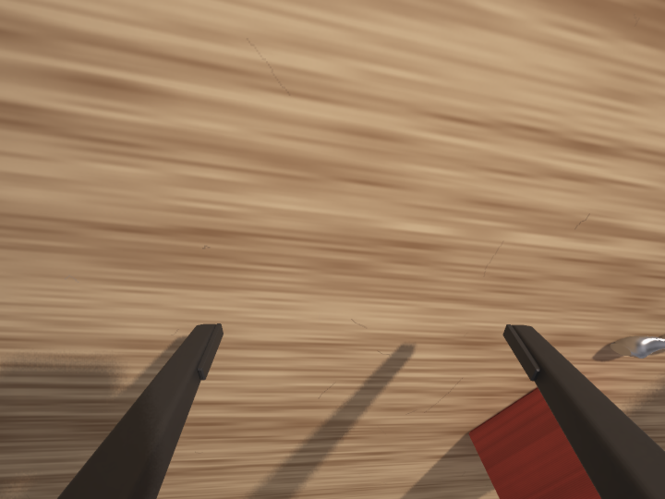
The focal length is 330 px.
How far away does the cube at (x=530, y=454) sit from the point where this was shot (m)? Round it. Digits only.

0.15

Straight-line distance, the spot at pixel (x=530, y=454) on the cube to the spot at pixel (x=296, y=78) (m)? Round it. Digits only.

0.18

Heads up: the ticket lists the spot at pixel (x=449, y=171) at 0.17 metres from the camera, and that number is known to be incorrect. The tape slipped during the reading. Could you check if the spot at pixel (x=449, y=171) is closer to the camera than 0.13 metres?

yes

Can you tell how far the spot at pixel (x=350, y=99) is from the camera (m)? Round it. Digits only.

0.08

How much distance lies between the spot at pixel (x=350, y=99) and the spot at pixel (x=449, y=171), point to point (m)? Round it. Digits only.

0.04

